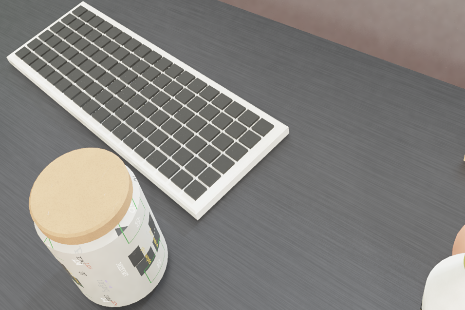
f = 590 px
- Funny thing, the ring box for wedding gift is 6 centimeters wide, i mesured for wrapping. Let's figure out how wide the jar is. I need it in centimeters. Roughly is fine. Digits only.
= 8
